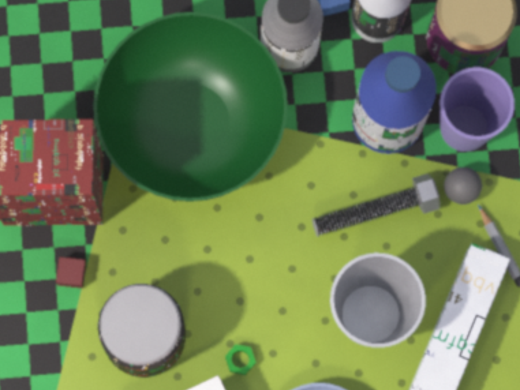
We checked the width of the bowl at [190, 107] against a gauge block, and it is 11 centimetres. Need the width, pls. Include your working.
Real span ≈ 11.0 cm (from the question)
No estimate is needed, so the answer is 11.0 cm.
